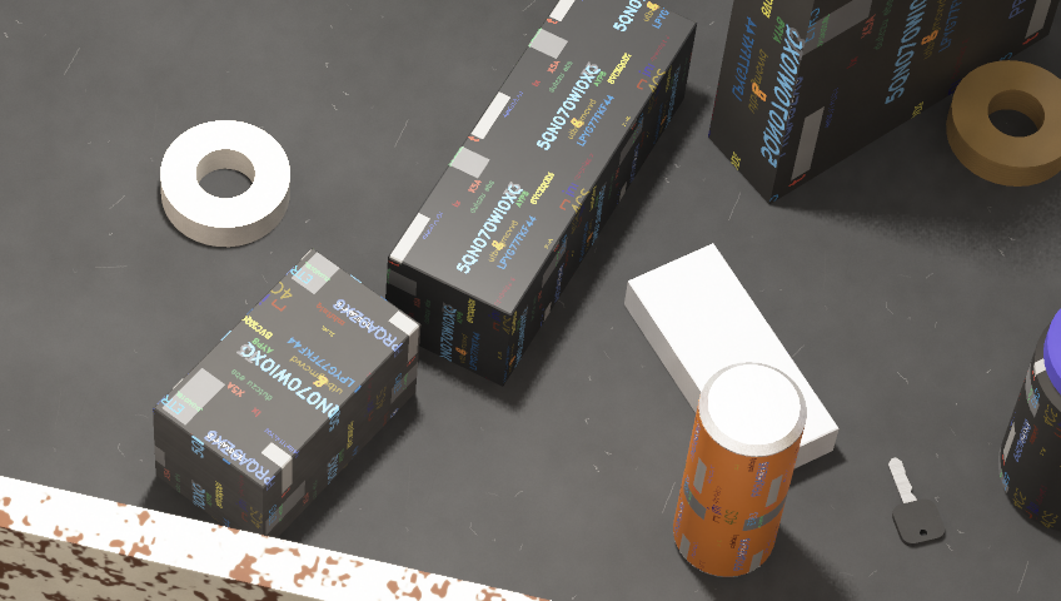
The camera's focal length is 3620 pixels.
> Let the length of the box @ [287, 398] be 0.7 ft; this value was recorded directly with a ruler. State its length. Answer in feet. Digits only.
0.7
